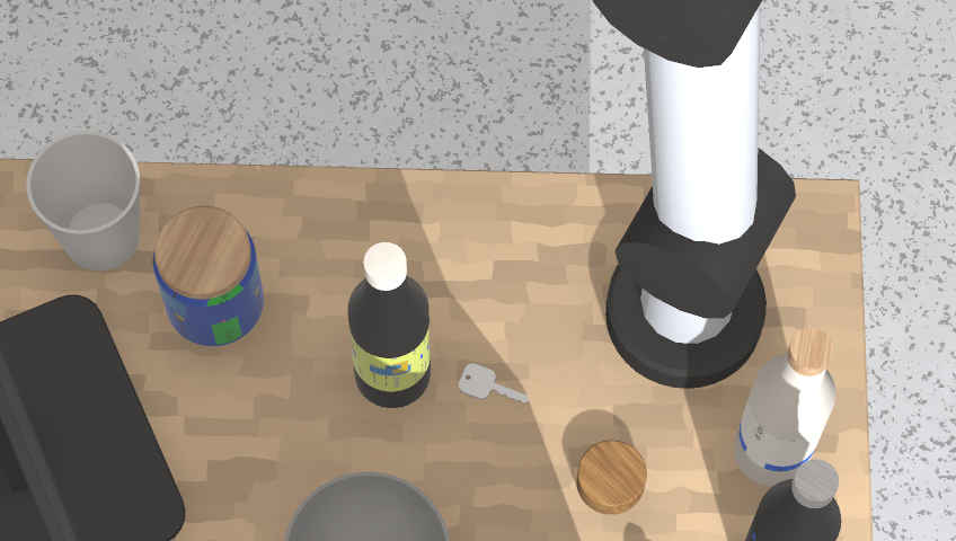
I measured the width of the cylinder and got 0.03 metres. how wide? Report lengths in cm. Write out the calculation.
Physical size ≈ 3.0 cm (from the question)
Answer: 3.0 cm
